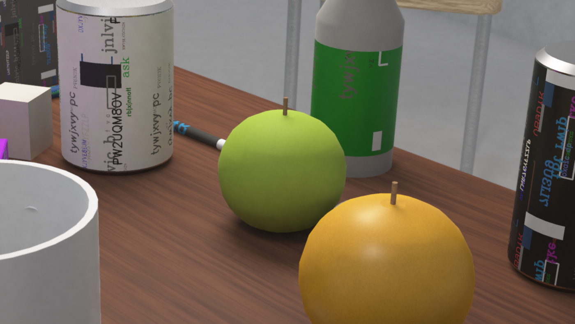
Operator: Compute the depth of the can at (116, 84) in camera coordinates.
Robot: Roughly 0.62 meters
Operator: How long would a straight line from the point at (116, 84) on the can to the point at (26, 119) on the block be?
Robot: Roughly 0.076 meters
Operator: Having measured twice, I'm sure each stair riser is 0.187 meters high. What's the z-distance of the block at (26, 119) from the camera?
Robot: Roughly 0.654 meters
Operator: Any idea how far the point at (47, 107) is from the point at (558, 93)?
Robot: Roughly 0.348 meters
